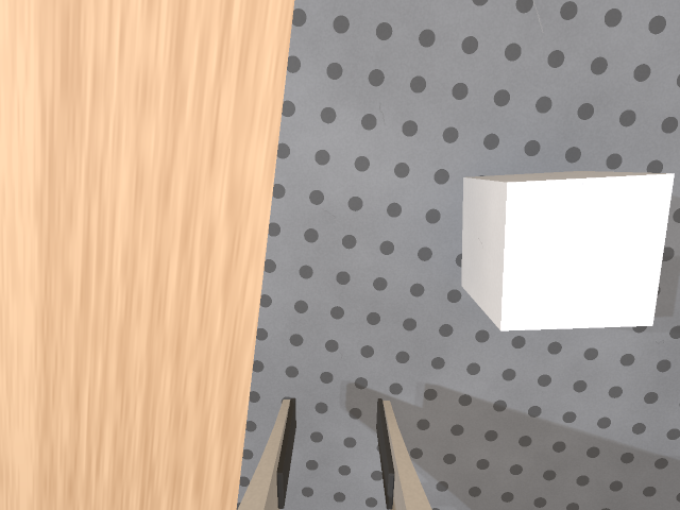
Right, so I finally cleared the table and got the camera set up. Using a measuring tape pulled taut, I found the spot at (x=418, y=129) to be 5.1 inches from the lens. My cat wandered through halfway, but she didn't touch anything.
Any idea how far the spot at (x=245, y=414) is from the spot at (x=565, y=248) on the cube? 5.2 inches
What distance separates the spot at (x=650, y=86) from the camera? 4.9 inches
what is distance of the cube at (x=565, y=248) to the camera 3.8 inches
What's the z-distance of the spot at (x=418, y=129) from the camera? 5.1 inches
